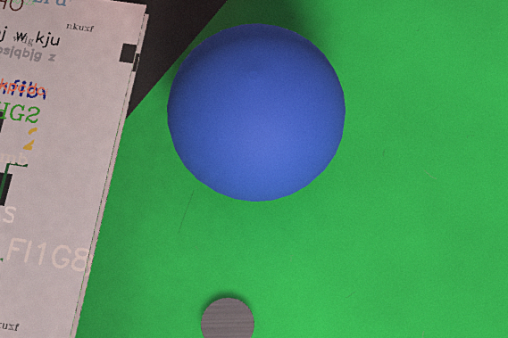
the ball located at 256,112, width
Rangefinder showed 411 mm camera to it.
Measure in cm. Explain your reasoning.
Distance from the camera ~ 41.1 cm (your figure)
Opposite edges: (171, 137), (341, 86)
Size in pixels = sqrt((341 - 171)**2 + (137 - 86)**2) = 177 px
Focal length ~ 1020 px
Physical size = distance from the camera * size in pixels / focal length = 41.1 * 177 / 1020 = 7.1 cm
